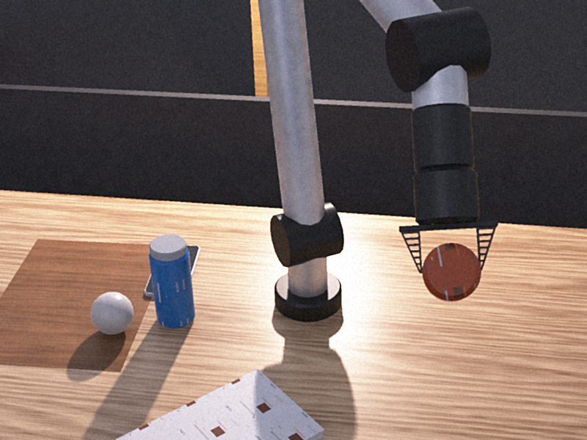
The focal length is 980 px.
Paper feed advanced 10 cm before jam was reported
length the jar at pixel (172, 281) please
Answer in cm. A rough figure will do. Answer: 15 cm
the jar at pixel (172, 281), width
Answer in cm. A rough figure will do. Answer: 6 cm
